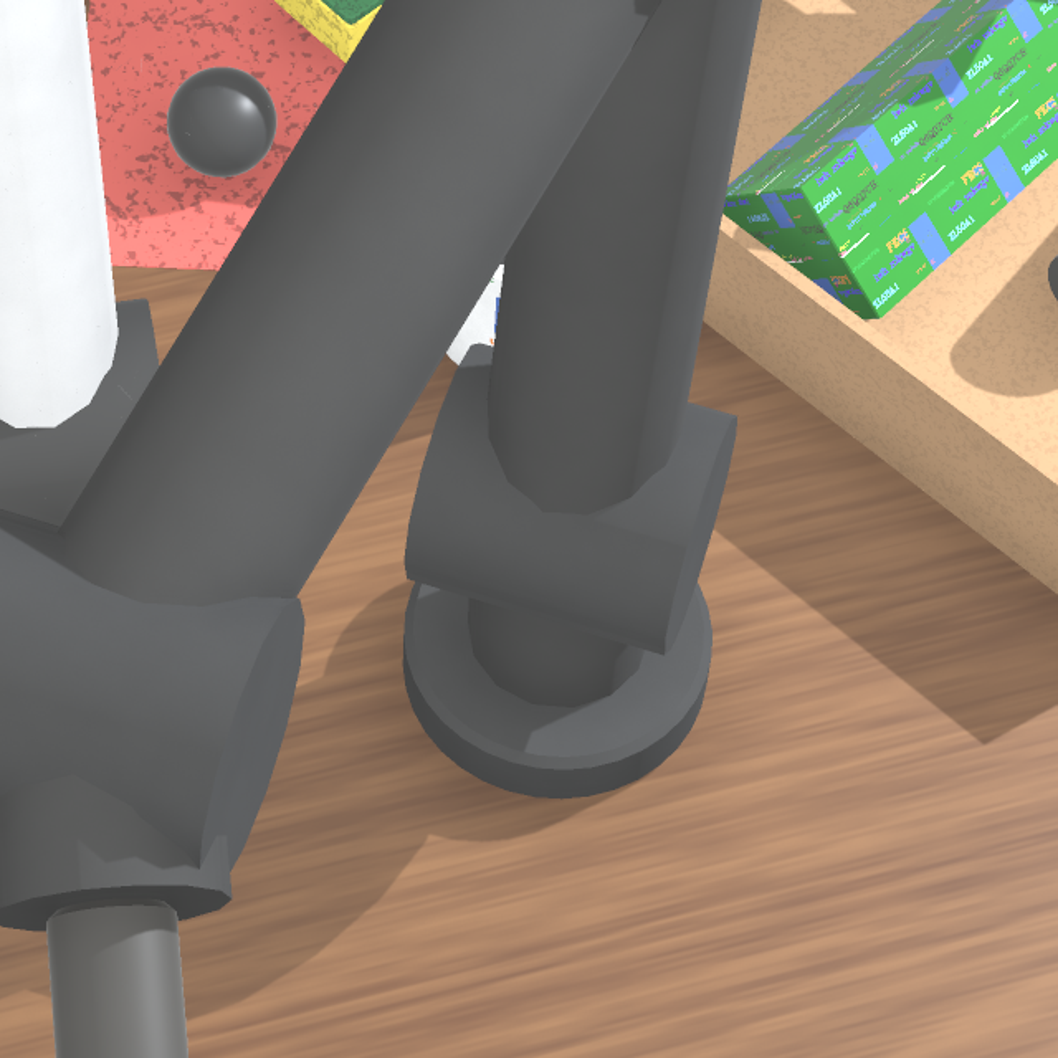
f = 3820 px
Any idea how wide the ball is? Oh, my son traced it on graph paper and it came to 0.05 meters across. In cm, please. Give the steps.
Real size = 5.0 cm (your figure)
So the width is 5.0 cm.
